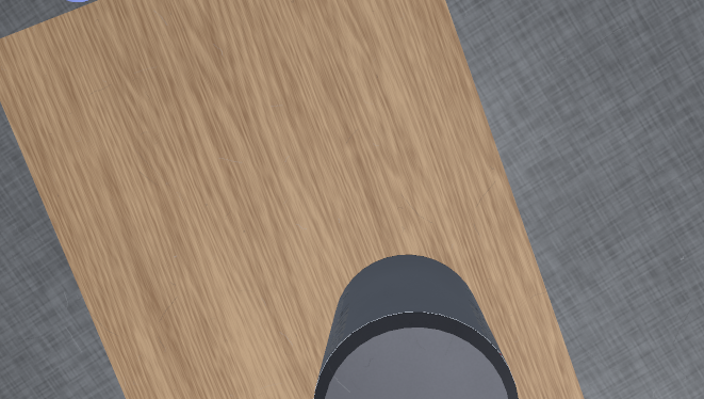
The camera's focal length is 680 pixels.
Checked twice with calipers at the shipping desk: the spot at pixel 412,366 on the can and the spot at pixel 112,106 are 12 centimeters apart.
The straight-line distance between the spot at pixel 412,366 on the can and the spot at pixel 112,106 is 12 centimeters.
